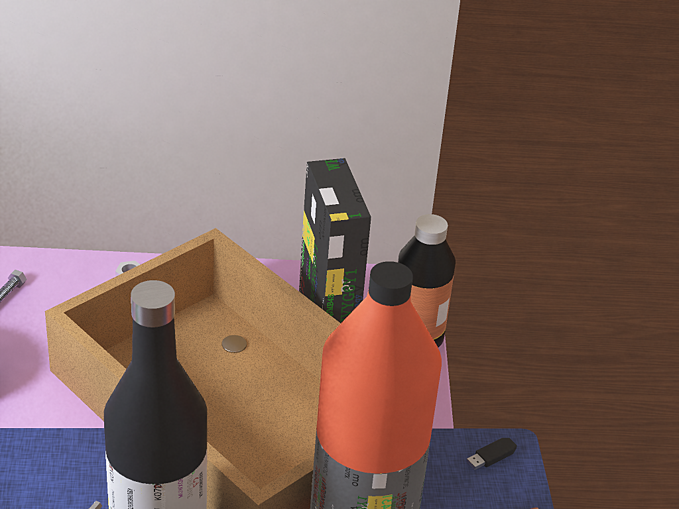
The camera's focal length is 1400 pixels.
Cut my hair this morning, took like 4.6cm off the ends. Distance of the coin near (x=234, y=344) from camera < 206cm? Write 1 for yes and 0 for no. 1
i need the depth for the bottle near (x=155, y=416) 100cm
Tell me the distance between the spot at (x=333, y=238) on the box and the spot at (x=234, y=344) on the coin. 17cm
